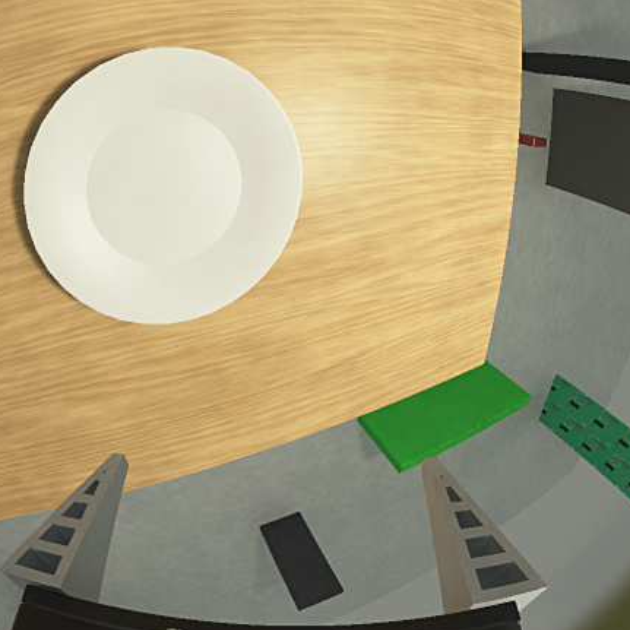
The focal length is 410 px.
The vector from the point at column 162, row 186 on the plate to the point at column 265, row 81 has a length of 13 centimetres.
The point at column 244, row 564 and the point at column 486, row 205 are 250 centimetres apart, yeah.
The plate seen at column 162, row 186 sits 31 centimetres from the camera.
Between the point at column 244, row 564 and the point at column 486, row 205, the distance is 250 centimetres.
